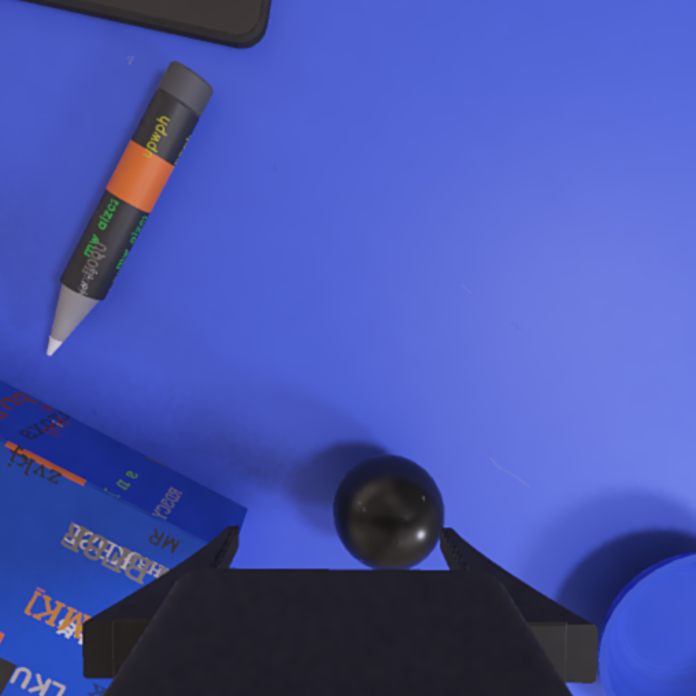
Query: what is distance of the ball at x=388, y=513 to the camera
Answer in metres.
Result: ~0.169 m.
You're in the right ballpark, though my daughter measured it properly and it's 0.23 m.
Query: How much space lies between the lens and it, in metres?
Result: 0.23 m.
